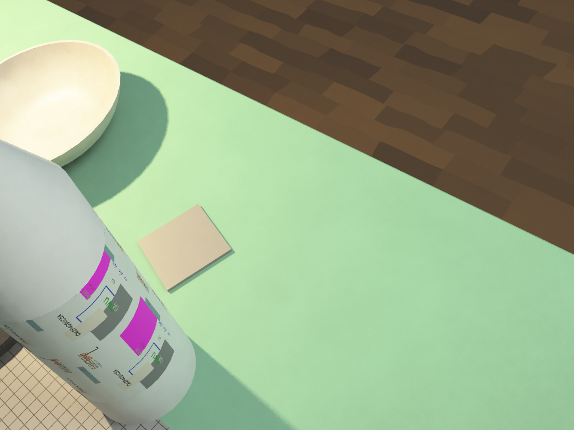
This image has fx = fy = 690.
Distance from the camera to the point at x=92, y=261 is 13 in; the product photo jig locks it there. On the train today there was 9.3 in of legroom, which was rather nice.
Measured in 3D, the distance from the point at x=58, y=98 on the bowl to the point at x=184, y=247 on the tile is 9 in.
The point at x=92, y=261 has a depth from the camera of 13 in.
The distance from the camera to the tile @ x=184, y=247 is 20 in.
